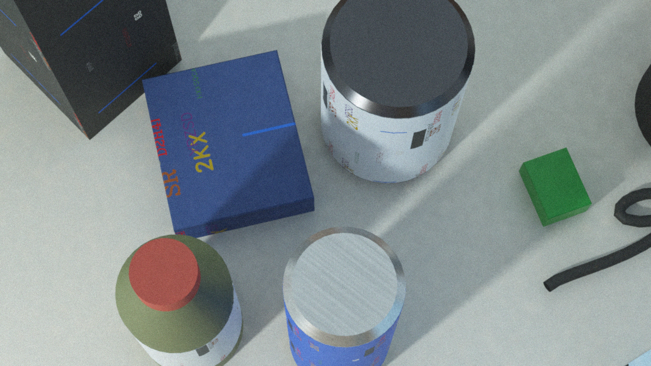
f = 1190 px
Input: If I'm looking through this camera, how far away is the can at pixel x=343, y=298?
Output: 504 millimetres
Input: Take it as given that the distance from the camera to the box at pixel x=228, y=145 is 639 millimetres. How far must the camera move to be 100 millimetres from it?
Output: 539 millimetres
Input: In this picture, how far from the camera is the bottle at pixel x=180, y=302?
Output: 514 millimetres
